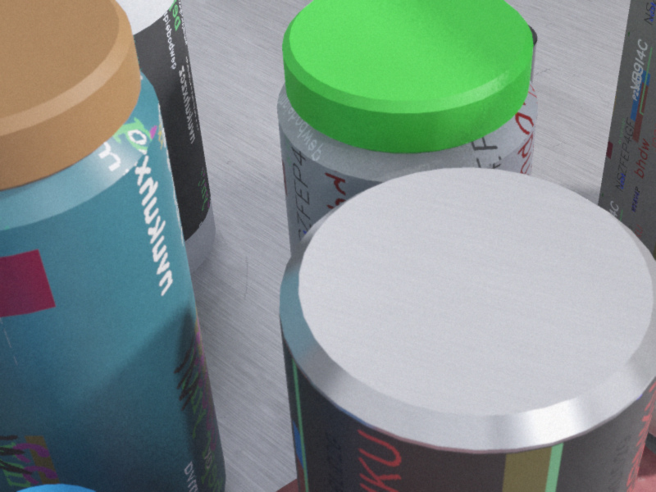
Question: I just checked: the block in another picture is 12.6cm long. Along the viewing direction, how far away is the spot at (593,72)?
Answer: ~44.7cm

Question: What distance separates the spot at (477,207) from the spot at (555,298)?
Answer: ~2.9cm

